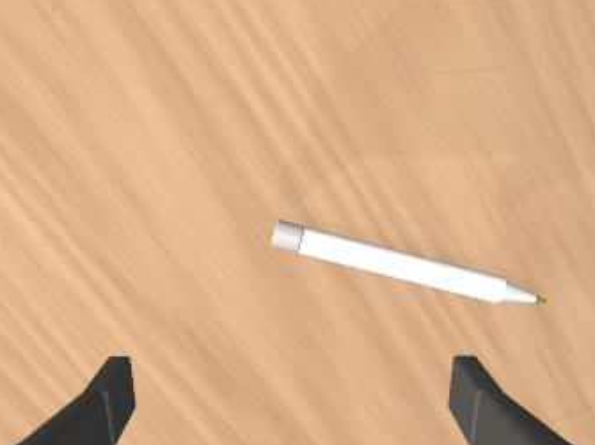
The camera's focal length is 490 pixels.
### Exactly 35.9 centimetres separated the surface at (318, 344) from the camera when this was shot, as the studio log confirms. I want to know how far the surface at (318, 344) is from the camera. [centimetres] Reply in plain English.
It's 35.9 centimeters.

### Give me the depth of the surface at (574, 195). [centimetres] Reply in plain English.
34 centimeters.

